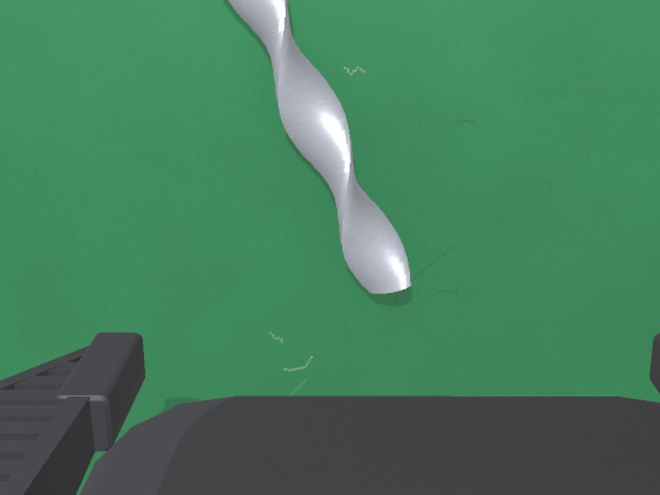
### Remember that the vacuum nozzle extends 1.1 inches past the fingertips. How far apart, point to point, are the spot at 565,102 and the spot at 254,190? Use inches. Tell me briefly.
That's roughly 2.4 inches.

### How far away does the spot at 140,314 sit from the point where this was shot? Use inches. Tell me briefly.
7.2 inches, roughly.

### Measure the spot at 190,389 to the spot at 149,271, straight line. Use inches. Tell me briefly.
Straight line: 1 inch.

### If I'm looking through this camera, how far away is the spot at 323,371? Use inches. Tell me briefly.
I'd say 7.4 inches.

